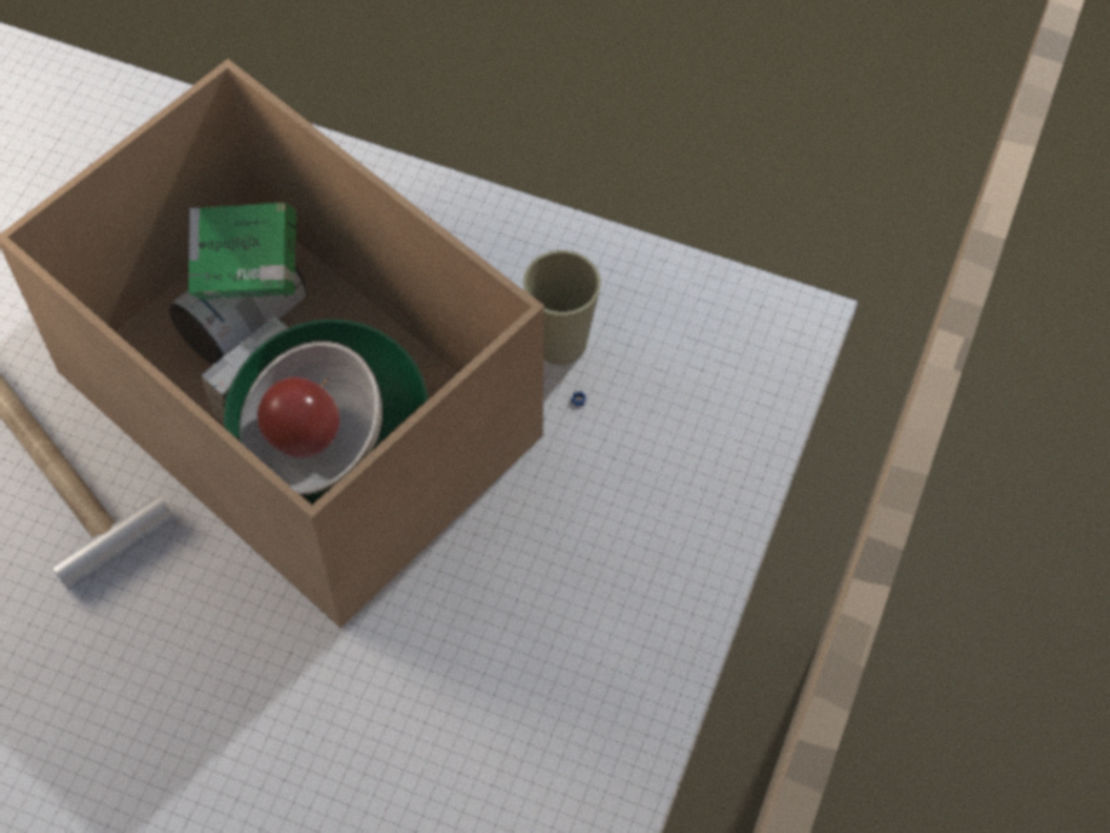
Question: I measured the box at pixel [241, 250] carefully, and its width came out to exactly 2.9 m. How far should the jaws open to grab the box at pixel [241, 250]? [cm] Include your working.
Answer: 2.9 m can't be right, so I'll go by the picture.
Distance from the camera: about 159.8 cm
Edges: (189, 251), (293, 251)
Apparent size = 293 - 189 = 104 px
Focal length: about 1790 px
True size = distance from the camera * apparent size / focal length = 159.8 * 104 / 1790 = 9.3 cm
